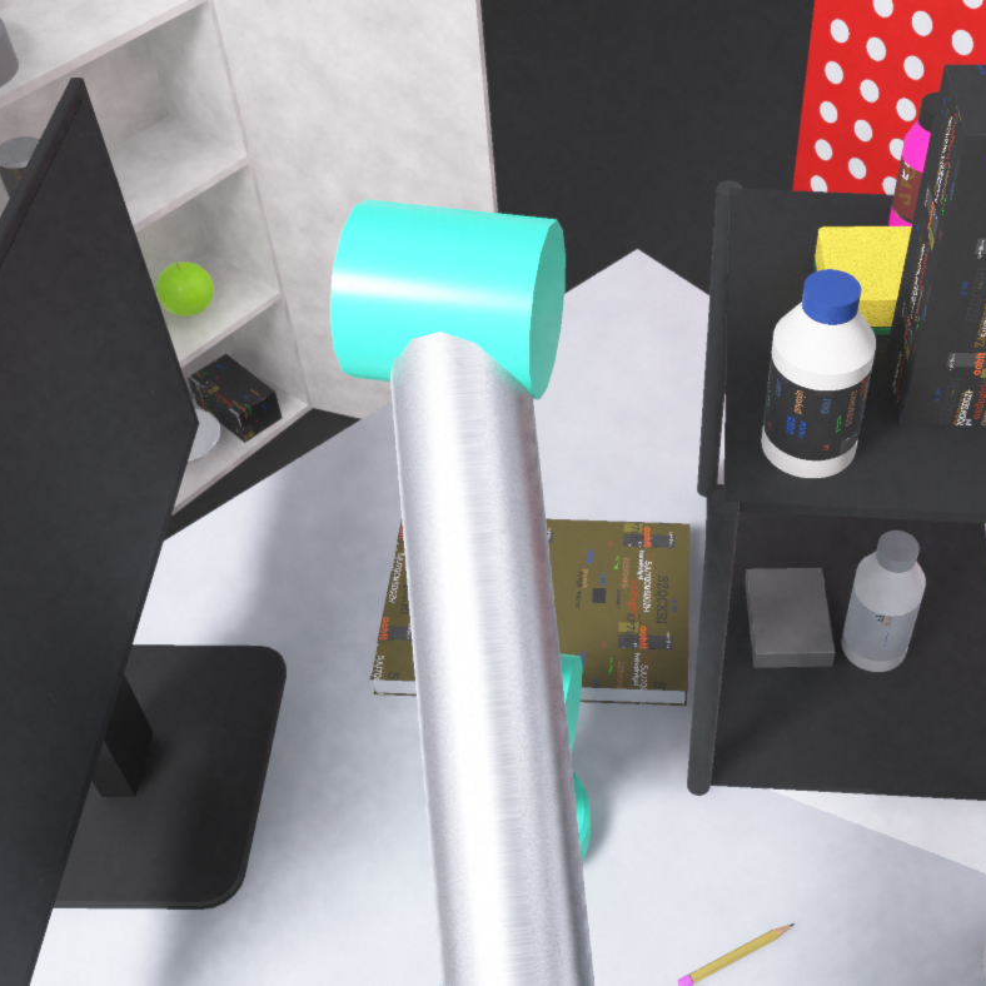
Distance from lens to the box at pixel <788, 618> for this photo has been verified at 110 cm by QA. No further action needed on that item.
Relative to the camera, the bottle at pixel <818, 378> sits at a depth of 73.2 cm.
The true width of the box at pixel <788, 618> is 6.5 cm.
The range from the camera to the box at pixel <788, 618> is 110 cm.
